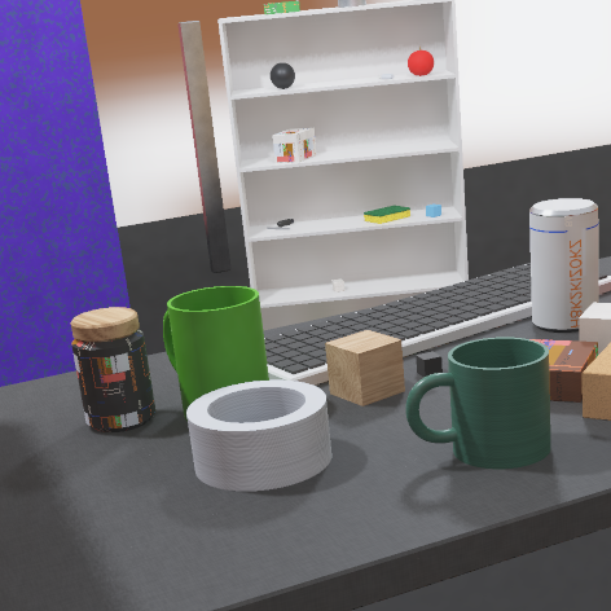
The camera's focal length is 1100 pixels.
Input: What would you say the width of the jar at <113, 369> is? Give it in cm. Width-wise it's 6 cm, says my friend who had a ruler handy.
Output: 6 cm
